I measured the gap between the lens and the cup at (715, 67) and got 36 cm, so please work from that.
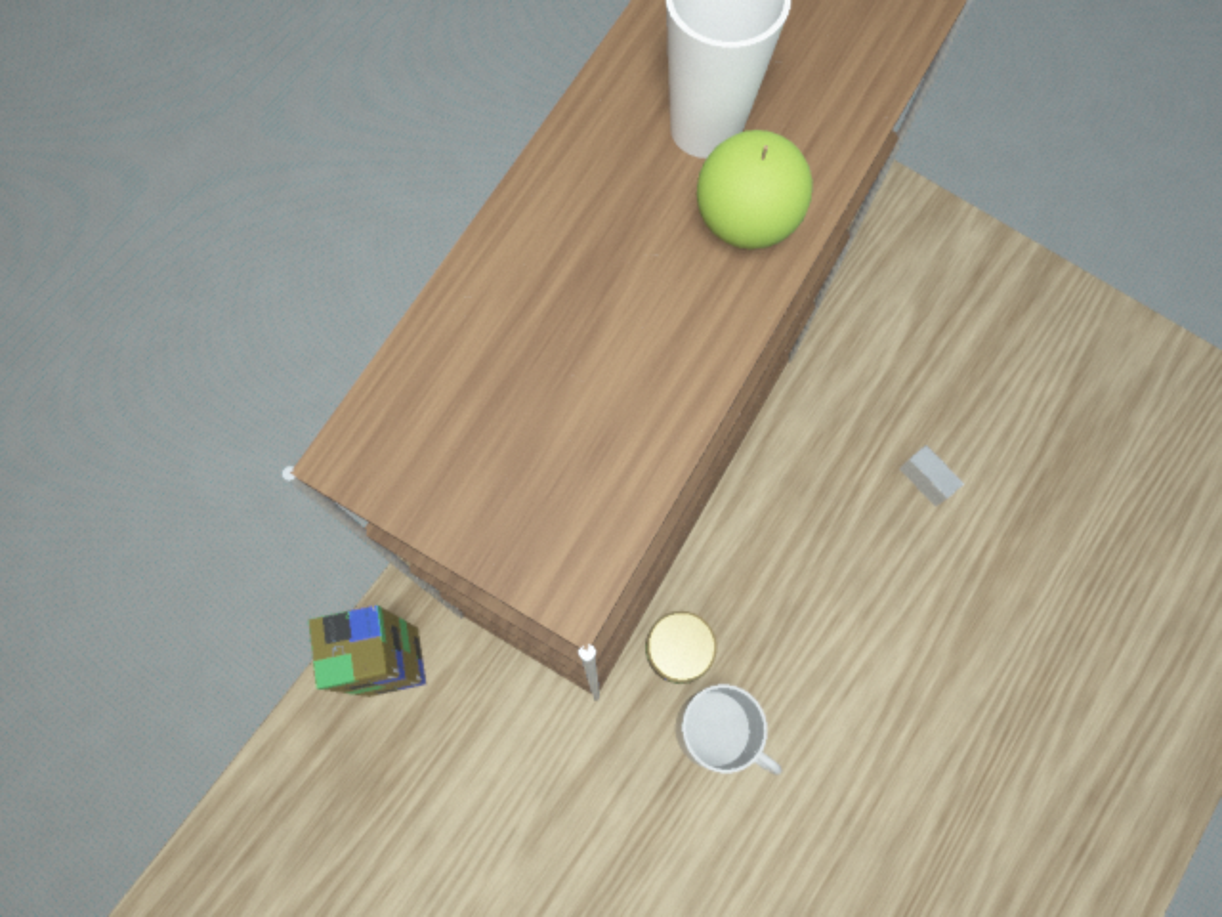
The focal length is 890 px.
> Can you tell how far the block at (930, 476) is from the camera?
84.3 cm
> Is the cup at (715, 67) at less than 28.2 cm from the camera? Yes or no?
No
